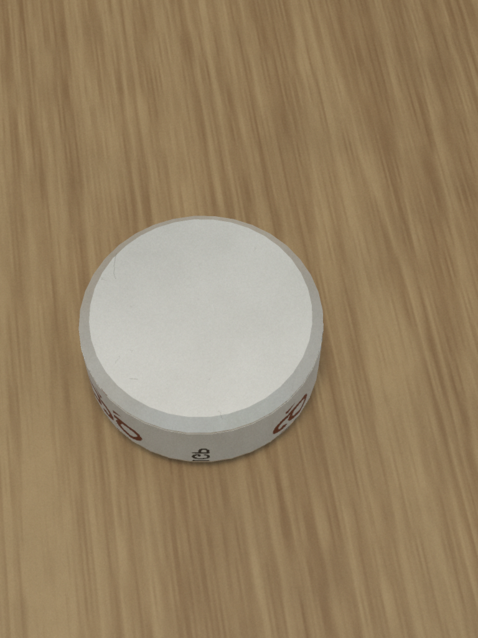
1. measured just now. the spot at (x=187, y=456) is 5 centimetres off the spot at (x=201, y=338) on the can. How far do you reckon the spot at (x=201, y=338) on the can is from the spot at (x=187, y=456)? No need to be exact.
5 centimetres
